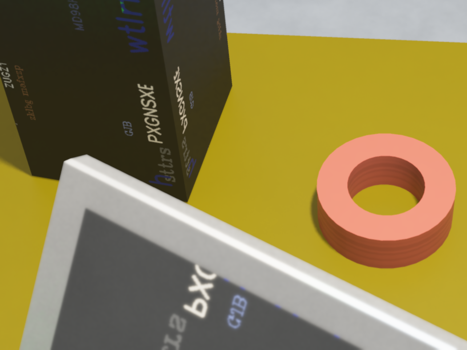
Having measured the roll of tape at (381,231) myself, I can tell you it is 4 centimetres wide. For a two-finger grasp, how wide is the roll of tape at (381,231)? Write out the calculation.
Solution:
Real size ≈ 4.0 cm, as given
Answer: 4.0 cm
